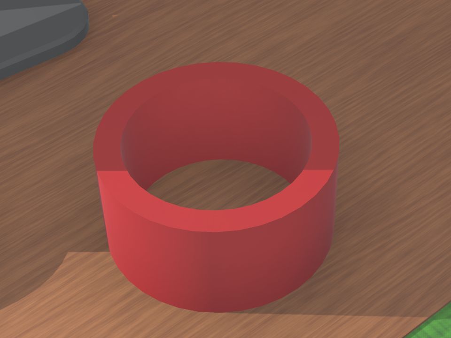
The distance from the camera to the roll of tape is 39 cm.
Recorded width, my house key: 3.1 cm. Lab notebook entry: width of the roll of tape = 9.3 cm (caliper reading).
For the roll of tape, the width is 9.3 cm.
